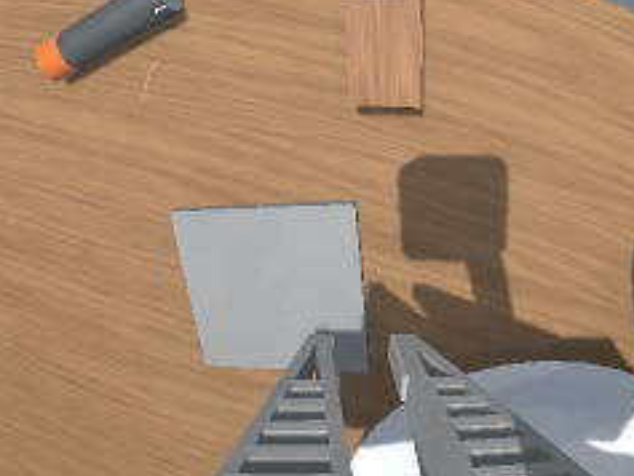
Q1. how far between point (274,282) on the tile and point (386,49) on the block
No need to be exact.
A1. 4 inches

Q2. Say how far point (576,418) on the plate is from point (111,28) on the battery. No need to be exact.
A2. 10 inches

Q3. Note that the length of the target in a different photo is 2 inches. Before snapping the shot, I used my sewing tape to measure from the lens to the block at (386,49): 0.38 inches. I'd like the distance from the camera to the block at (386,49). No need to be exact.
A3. Roughly 7 inches. The 0.38 inches figure must have the wrong number or unit.

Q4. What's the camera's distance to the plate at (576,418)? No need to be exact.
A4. 10 inches

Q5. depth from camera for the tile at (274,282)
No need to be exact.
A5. 10 inches

